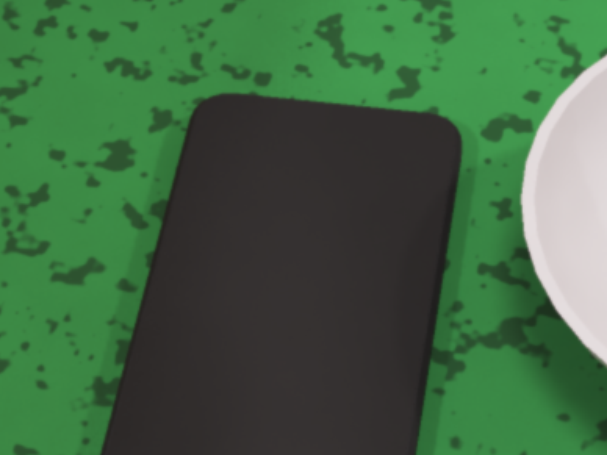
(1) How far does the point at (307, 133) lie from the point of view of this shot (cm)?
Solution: 53.8 centimetres.
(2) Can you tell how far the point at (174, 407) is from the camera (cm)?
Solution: 48.7 centimetres.
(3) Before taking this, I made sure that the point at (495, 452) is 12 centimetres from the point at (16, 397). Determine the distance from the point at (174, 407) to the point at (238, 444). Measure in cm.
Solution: 1.9 centimetres.
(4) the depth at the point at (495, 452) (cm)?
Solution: 48.8 centimetres.
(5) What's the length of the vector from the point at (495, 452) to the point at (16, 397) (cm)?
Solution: 12 centimetres.
